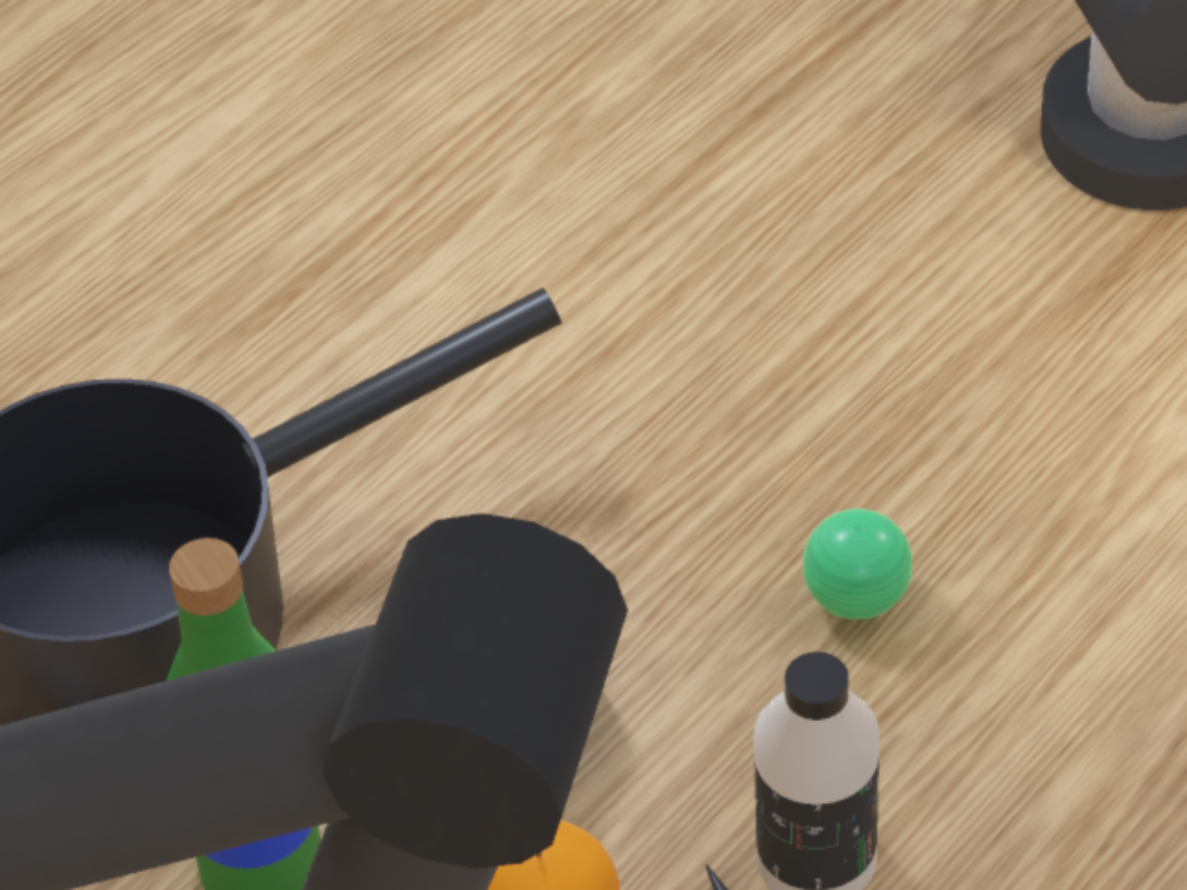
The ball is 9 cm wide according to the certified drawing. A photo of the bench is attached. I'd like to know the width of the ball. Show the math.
Real size ≈ 9.0 cm (as stated)
No estimate is needed, so the answer is 9.0 cm.
